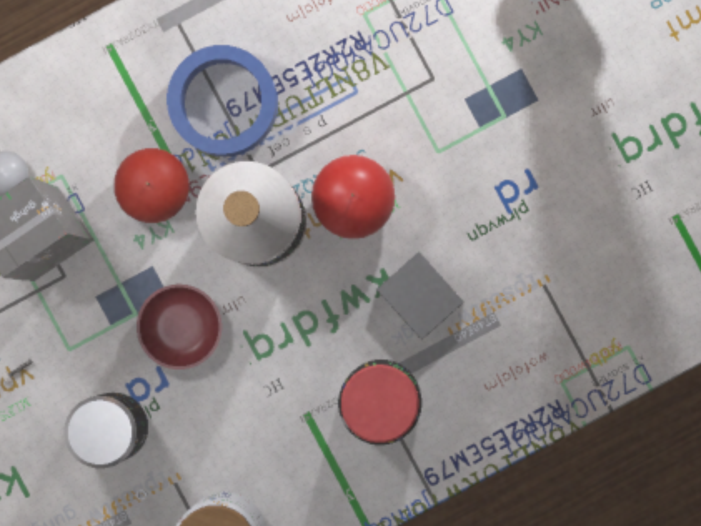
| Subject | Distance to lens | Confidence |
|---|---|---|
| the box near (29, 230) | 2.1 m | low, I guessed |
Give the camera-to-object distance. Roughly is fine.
2.4 m
